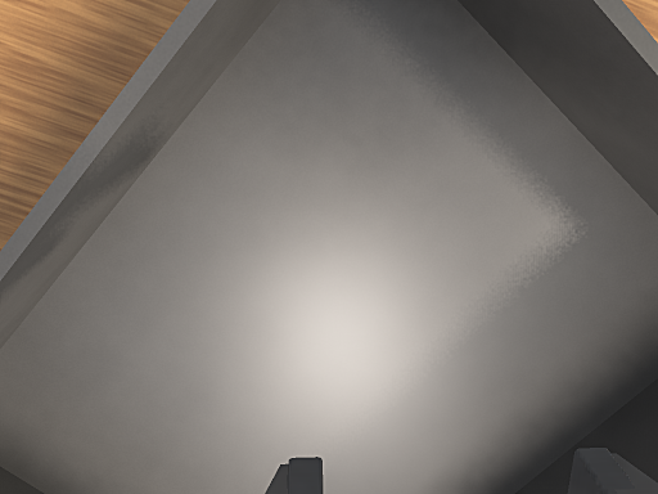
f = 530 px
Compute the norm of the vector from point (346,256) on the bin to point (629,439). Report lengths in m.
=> Around 0.156 m
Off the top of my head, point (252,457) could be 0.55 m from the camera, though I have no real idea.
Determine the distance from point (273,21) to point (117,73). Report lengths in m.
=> Around 0.065 m
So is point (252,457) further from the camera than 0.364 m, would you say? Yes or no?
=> No
